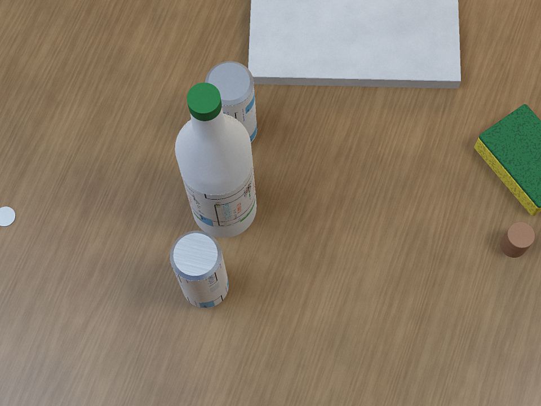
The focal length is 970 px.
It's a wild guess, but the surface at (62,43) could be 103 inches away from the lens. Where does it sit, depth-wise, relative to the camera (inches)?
47.8
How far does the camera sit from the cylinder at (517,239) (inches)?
42.5
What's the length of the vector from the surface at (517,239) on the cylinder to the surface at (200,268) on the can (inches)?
14.2
